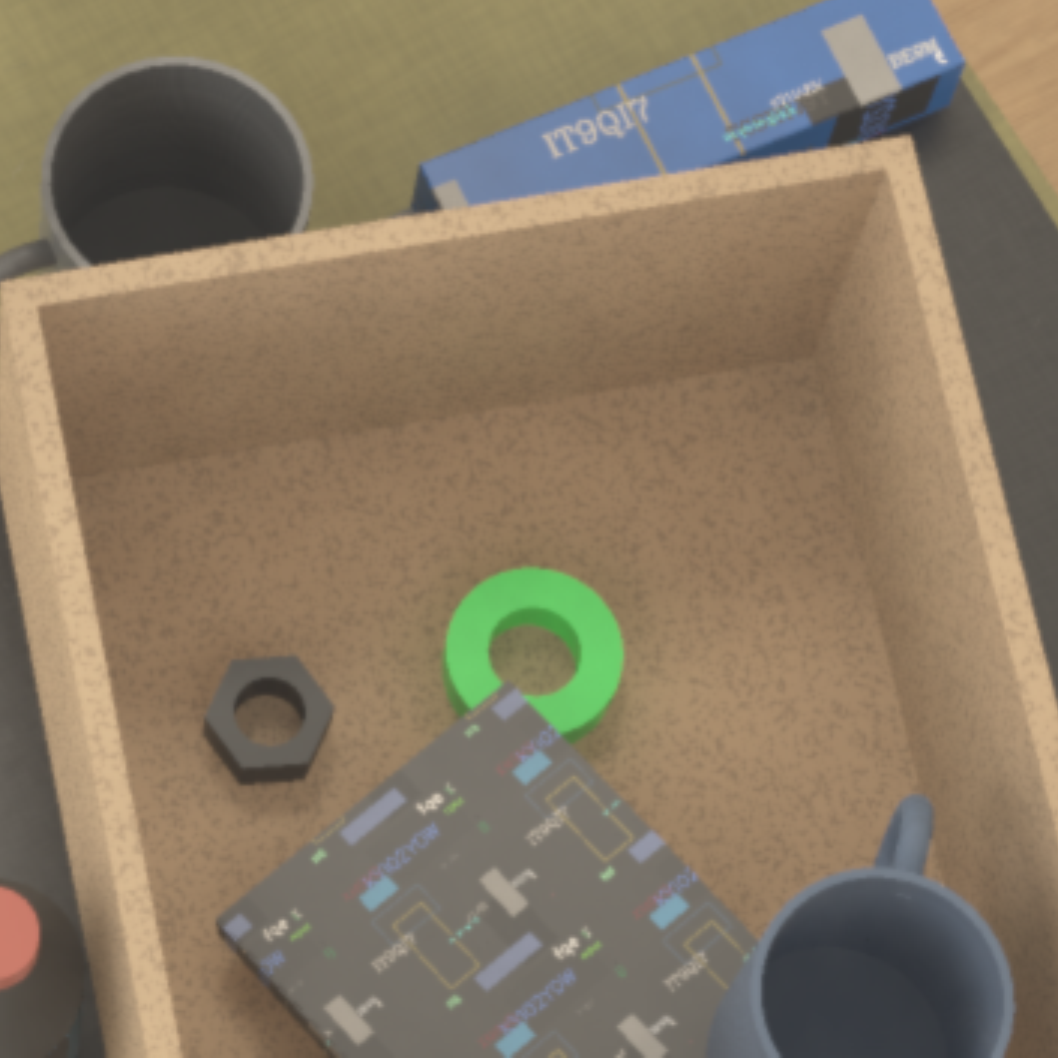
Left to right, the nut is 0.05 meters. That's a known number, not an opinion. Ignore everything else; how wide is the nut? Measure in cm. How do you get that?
True size ≈ 5.0 cm (given)
No estimate is needed, so the answer is 5.0 cm.
